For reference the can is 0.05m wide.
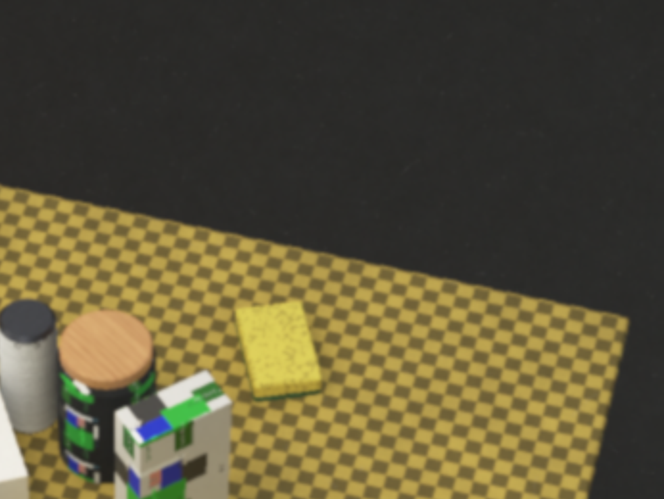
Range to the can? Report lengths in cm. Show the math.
Actual span = 5.0 cm (given)
Endpoints: (0, 365), (54, 365)
Span in the image = 54 - 0 = 54 px
Focal length: about 3000 px
Depth = focal length * actual span / span in the image = 3000 * 5.0 / 54 = 277.8 cm
